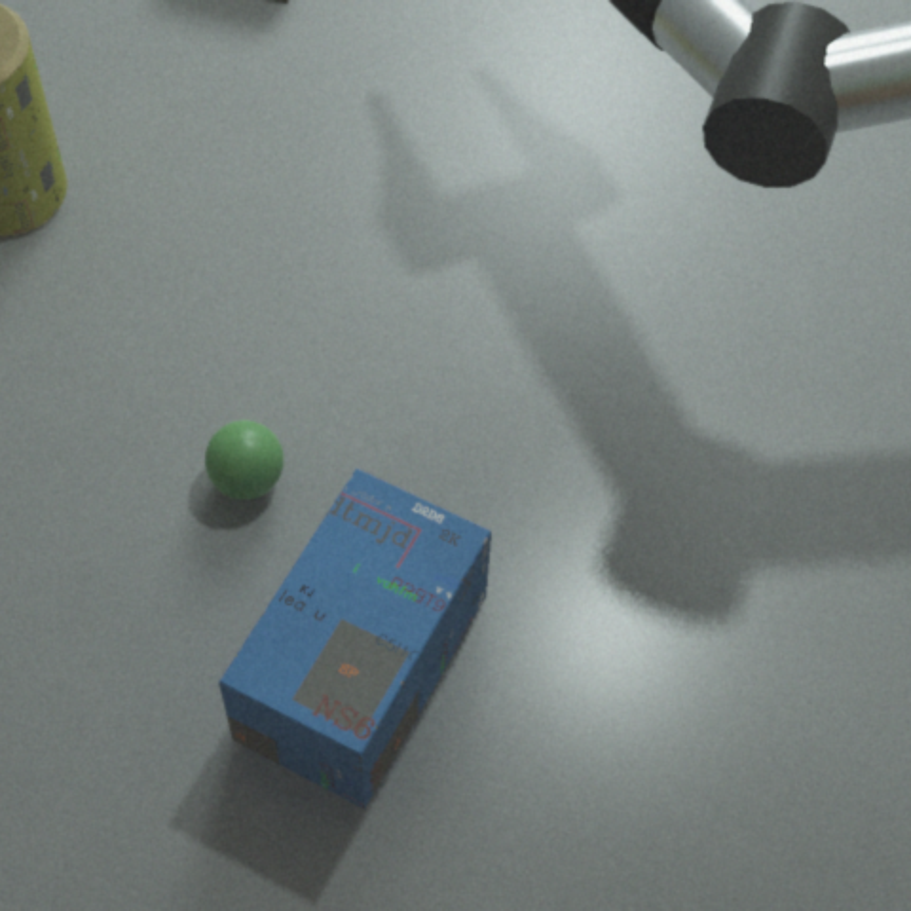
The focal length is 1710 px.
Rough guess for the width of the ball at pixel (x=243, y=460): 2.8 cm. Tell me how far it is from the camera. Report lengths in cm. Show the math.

Actual size: about 3.8 cm
Endpoints: (205, 460), (283, 460)
Size in pixels = 283 - 205 = 78 px
Distance = focal length * actual size / size in pixels = 1710 * 3.8 / 78 = 83.3 cm
